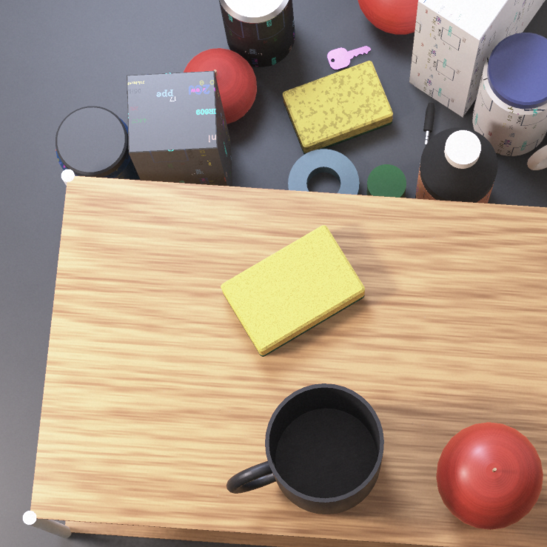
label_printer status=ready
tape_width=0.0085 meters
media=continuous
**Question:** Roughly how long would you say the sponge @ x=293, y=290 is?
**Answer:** roughly 0.1 meters

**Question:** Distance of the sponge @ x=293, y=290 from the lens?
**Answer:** roughly 1.31 meters

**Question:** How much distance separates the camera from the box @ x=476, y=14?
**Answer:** roughly 1.36 meters

